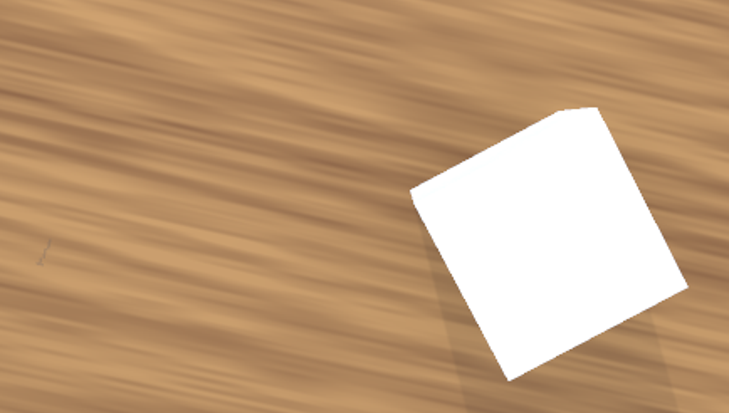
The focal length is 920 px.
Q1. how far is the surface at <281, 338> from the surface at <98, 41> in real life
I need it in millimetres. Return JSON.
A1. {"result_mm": 61}

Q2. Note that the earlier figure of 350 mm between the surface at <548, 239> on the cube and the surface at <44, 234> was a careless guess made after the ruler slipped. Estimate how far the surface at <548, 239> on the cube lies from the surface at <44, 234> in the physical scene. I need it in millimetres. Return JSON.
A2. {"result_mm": 90}

